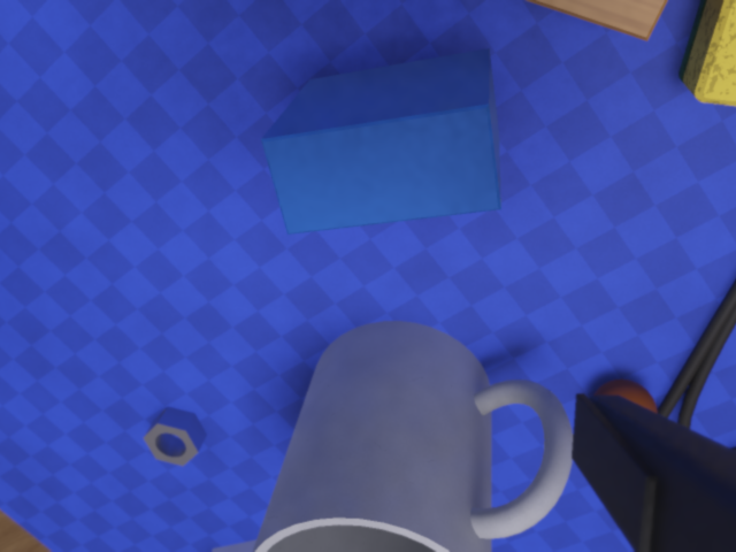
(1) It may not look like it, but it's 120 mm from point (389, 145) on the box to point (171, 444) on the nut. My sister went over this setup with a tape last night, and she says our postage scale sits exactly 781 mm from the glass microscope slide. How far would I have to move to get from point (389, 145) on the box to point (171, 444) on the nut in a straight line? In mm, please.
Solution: From what you told me, 120 mm.
